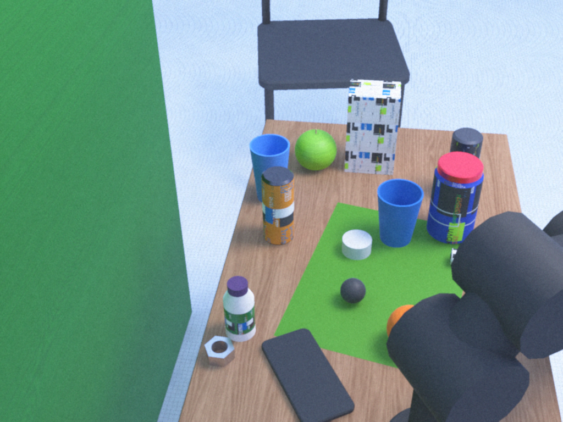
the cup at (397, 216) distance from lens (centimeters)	118.7
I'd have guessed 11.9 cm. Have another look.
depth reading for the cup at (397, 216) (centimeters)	118.7
